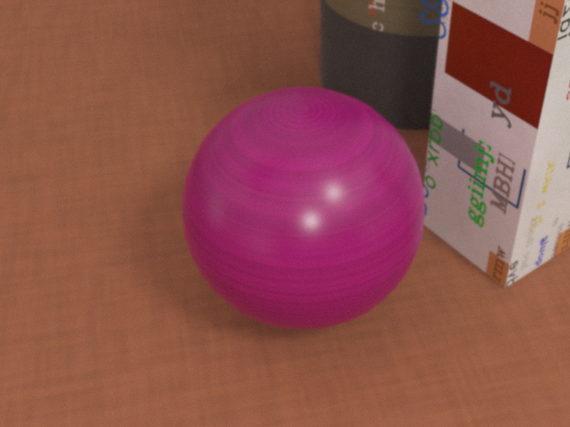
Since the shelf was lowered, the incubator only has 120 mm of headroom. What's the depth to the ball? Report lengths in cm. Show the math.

Actual span ≈ 6.3 cm
Opposite edges: (218, 122), (389, 293)
Span in pixels = √((389 − 218)² + (293 − 122)²) = 242 px
Focal length ≈ 840 px
Distance = focal length × actual span ÷ span in pixels = 840 × 6.3 ÷ 242 = 21.9 cm
